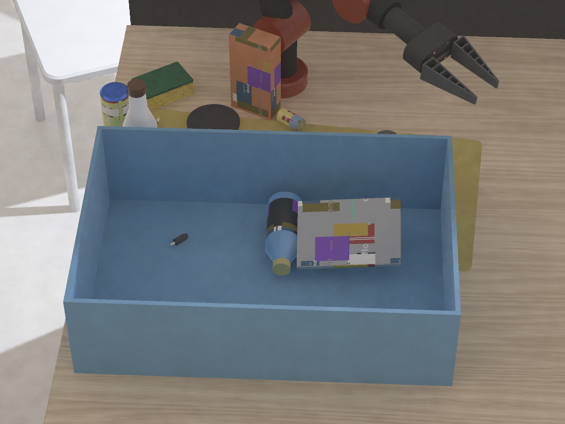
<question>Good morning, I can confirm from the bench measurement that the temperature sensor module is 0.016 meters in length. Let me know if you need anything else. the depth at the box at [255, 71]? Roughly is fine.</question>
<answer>2.8 meters</answer>
